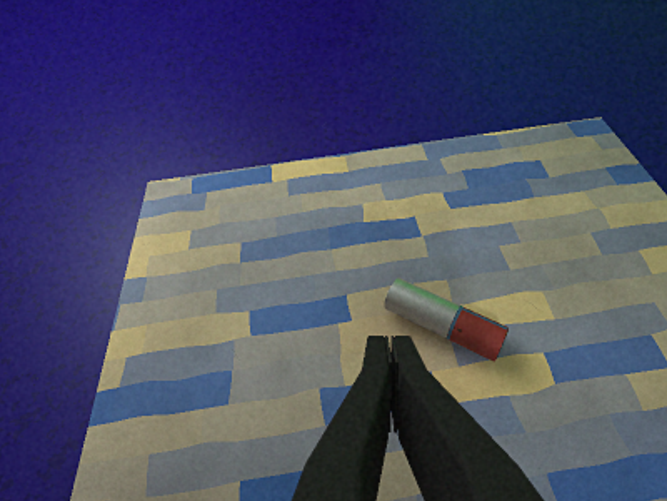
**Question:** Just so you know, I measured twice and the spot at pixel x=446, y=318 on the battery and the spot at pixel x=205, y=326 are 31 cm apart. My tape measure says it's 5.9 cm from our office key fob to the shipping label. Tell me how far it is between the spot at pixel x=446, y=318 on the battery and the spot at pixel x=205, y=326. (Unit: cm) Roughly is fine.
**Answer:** 31 cm

